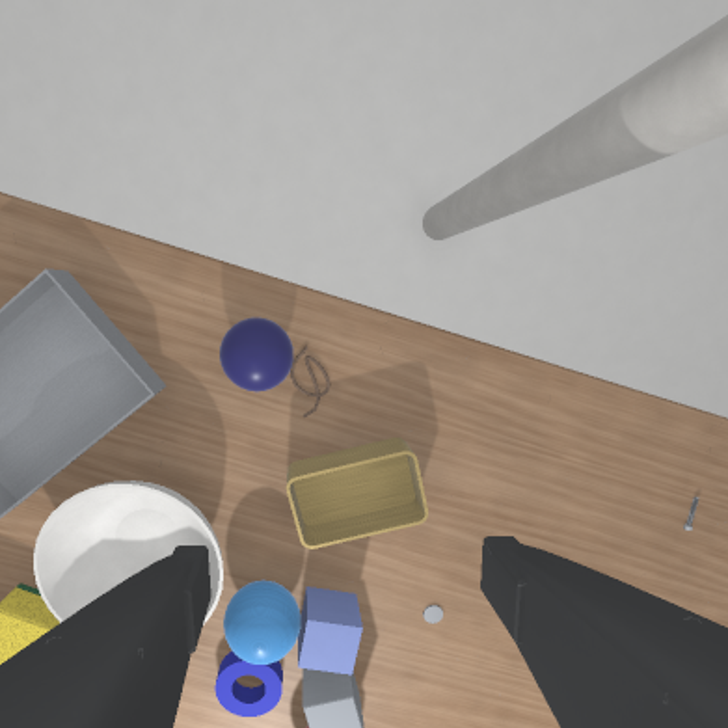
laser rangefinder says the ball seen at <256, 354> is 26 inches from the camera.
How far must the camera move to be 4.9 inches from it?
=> 21.1 inches.
